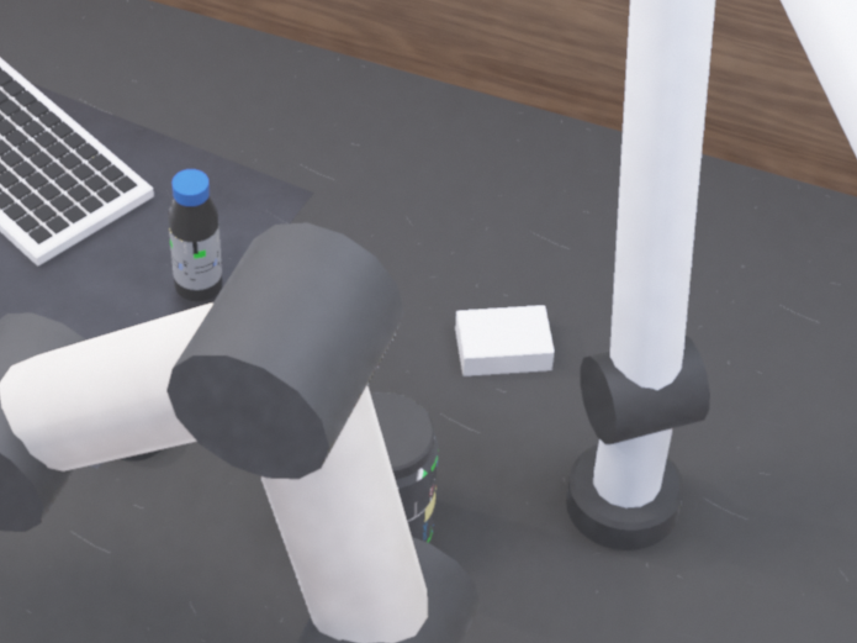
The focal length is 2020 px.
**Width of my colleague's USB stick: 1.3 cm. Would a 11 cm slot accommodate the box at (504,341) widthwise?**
Yep.

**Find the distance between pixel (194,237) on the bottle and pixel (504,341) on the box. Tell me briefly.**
It's about 27 cm.

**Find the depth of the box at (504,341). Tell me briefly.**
It's about 169 cm away.

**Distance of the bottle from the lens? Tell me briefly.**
Roughly 170 cm from the viewpoint.

